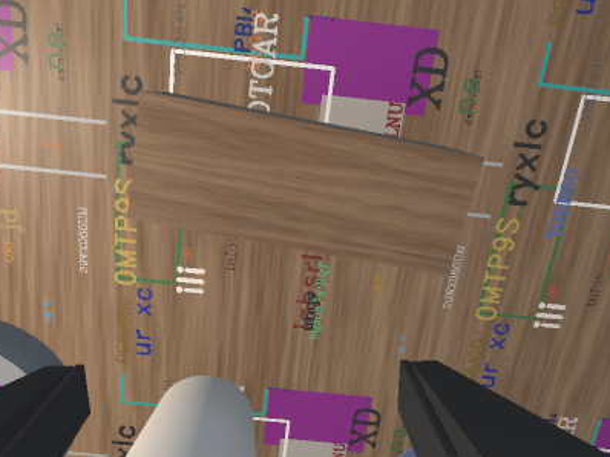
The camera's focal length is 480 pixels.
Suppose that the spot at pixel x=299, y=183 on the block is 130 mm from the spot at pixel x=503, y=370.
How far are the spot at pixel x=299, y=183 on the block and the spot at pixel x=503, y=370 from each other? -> 130 mm
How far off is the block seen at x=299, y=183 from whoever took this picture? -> roughly 146 mm
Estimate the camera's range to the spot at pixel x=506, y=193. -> roughly 188 mm
